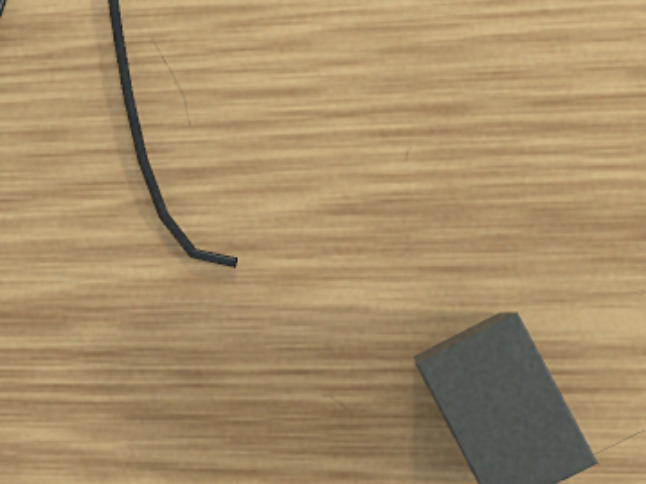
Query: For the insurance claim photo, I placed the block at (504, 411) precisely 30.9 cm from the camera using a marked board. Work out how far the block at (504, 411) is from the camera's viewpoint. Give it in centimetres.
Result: 30.9 cm
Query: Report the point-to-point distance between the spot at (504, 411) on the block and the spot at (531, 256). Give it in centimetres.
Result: 8.6 cm
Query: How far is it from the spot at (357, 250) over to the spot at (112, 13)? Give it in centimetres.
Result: 14.7 cm
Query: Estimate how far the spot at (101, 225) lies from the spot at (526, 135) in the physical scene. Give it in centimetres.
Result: 18.4 cm
